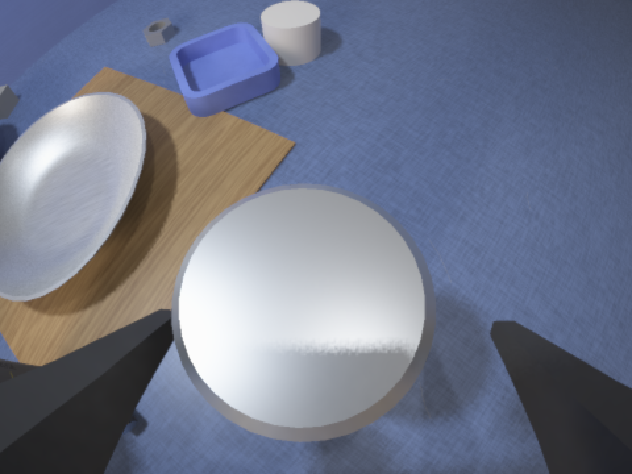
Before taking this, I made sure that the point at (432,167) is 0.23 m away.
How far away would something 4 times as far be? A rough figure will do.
0.92 m
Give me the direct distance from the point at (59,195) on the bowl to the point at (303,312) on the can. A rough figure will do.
Approximately 0.26 m
